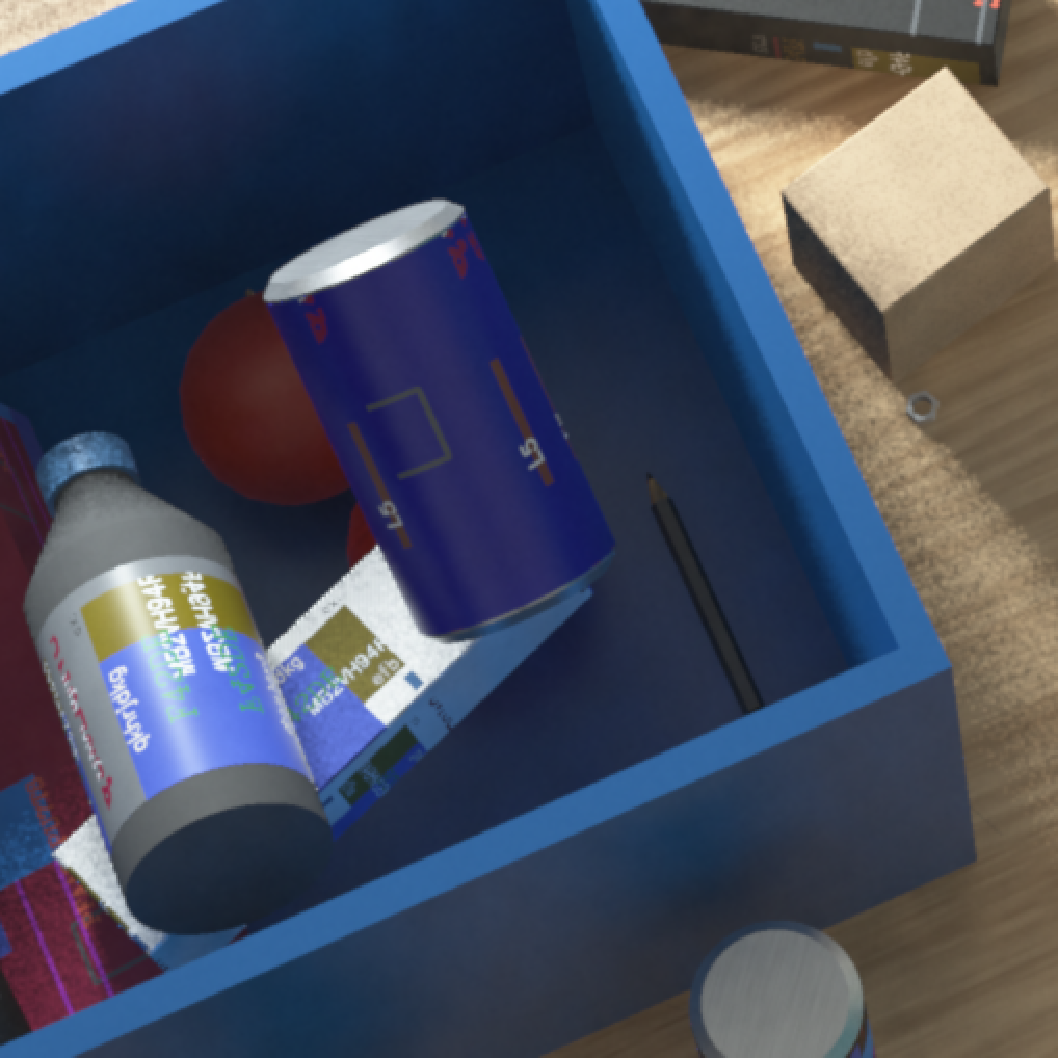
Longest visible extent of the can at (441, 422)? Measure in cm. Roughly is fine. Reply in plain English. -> 13 centimetres end to end.
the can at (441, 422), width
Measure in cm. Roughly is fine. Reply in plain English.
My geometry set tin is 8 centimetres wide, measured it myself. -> 6 centimetres wide.
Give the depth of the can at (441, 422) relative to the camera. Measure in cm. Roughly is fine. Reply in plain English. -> Maybe 205 centimetres.
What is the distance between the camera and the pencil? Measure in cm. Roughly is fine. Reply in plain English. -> 225 centimetres.
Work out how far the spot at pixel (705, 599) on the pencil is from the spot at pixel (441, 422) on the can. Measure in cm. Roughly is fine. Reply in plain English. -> 22 centimetres
